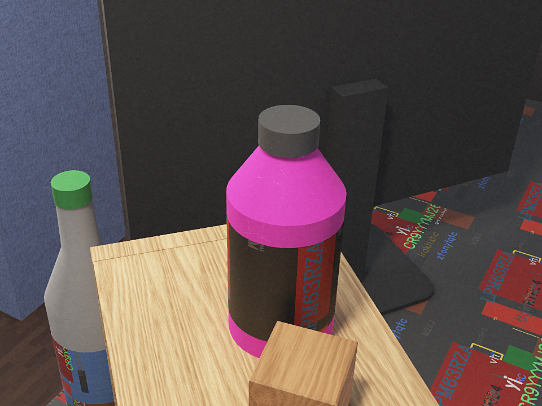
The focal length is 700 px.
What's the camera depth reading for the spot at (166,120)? The spot at (166,120) has a depth from the camera of 678 millimetres.
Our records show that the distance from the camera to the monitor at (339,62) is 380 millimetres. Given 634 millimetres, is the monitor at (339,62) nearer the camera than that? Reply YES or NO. YES
